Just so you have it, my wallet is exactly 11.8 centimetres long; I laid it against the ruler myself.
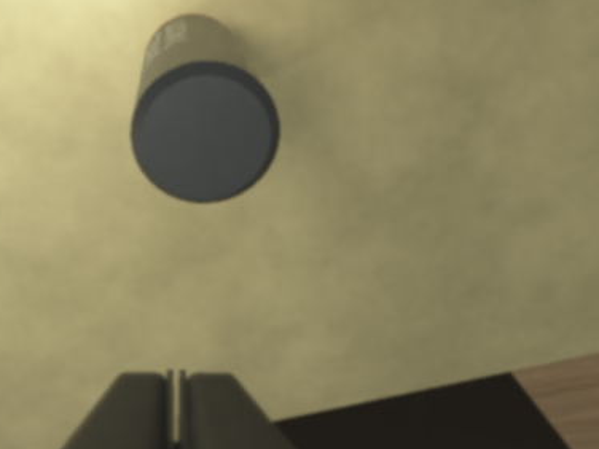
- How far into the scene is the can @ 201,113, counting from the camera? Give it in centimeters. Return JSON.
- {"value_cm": 19.6}
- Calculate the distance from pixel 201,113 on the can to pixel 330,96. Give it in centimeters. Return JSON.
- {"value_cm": 15.9}
